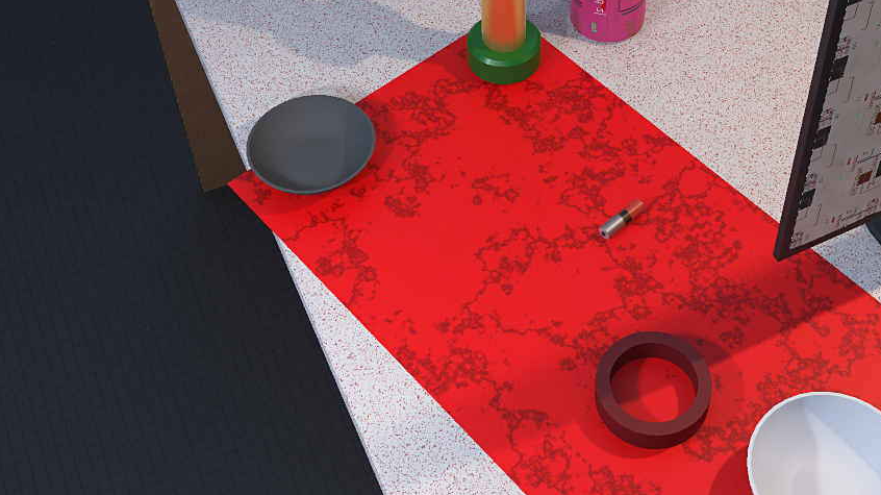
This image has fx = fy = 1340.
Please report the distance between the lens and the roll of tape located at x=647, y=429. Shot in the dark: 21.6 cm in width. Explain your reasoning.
Actual size ≈ 9.9 cm
Edge pixels: (595, 390), (711, 390)
Size in the image = 711 - 595 = 116 px
Distance from the camera = focal length · actual size / size in the image = 1340 · 9.9 / 116 = 114.4 cm
